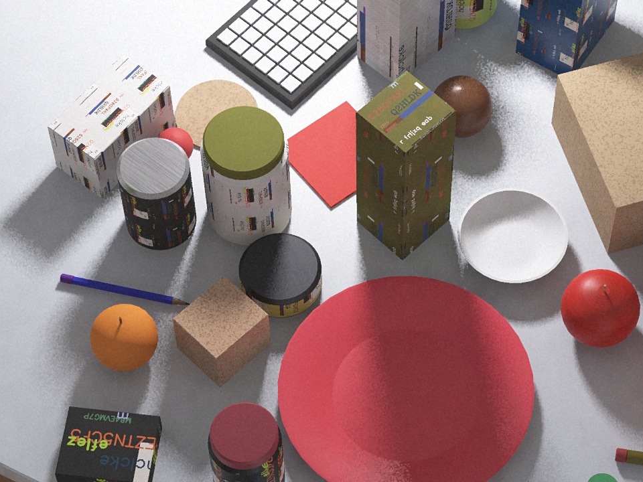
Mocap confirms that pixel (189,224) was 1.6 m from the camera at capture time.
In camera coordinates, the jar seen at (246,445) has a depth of 1.44 m.
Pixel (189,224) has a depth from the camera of 1.6 m.
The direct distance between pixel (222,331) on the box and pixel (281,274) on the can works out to 0.07 m.
